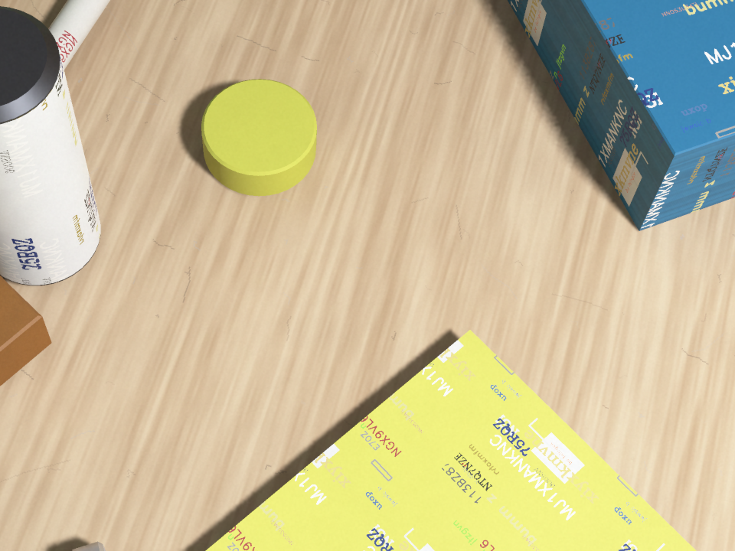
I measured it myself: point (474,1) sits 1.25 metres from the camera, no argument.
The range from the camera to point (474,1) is 1.25 metres.
